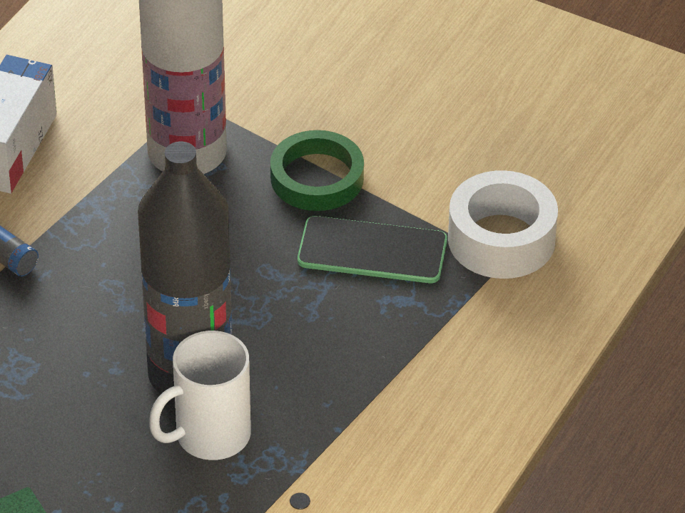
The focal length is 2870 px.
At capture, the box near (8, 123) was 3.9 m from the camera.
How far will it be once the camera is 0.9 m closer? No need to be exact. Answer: 3 m.
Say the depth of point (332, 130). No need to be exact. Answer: 4 m.
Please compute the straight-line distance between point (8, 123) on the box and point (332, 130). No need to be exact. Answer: 0.5 m.
